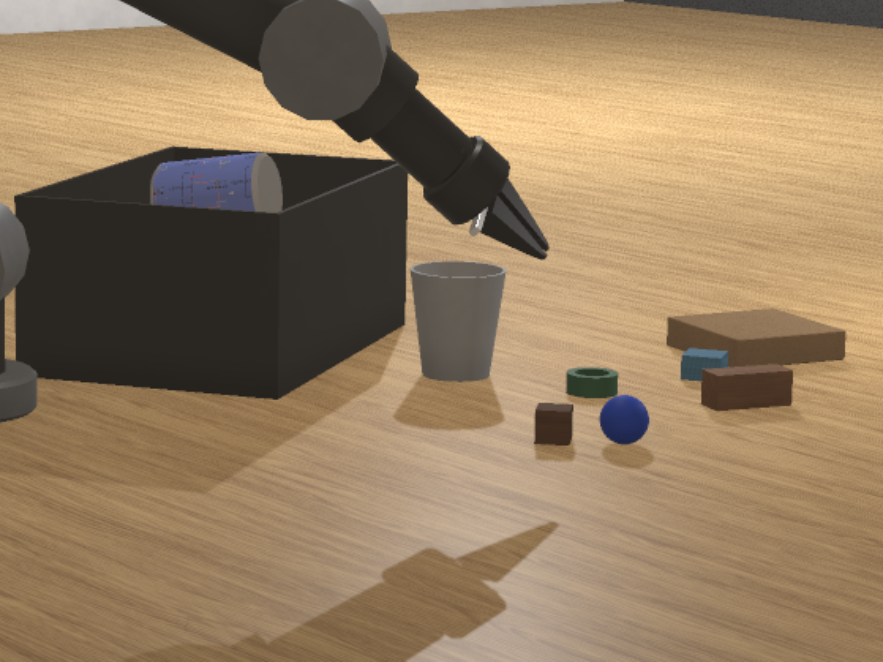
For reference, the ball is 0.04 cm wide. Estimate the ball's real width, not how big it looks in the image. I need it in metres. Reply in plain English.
About 0.04 m, going by the photo. Is 0.04 cm a typo?
